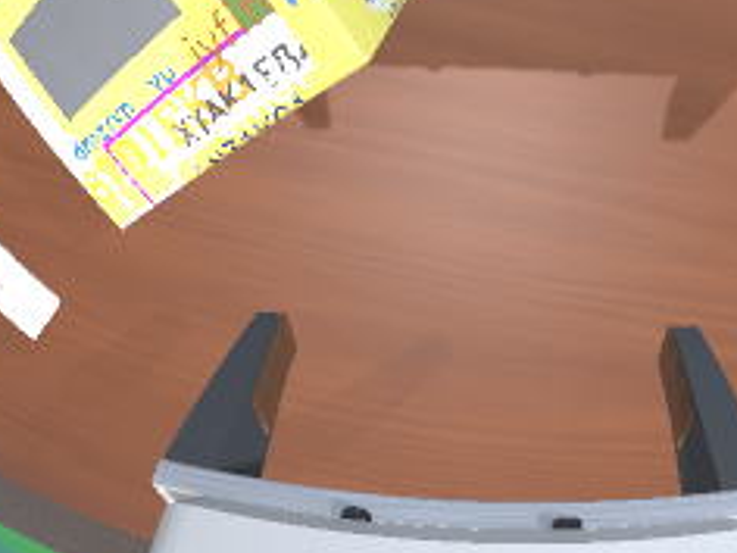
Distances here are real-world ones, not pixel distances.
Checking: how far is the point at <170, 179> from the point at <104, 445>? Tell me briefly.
It's about 298 mm.

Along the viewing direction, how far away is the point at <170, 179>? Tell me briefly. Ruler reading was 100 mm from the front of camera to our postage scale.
131 mm or so.

